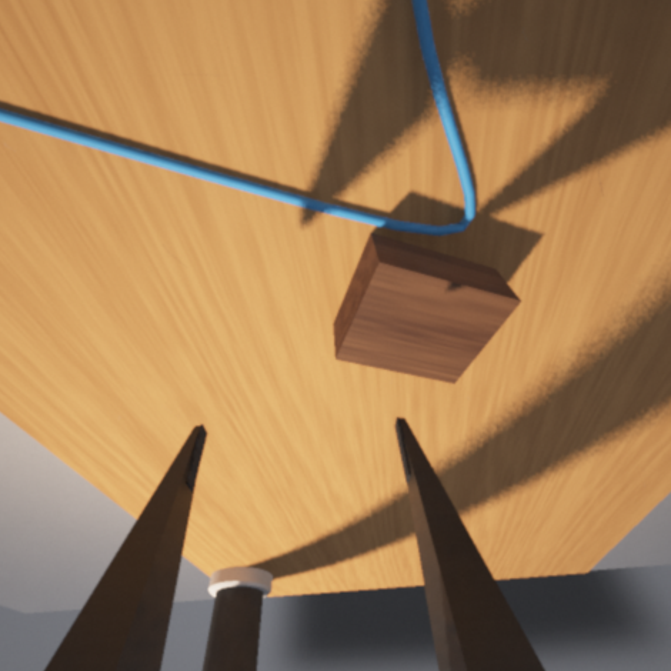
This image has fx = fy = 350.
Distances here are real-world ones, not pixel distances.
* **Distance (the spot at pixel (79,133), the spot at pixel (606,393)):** 35 centimeters
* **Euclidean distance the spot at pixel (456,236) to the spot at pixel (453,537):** 13.4 centimeters
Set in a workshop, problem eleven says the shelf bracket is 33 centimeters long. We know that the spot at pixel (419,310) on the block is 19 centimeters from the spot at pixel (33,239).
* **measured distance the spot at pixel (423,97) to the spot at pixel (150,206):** 12.6 centimeters
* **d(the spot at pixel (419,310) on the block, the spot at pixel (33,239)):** 19 centimeters
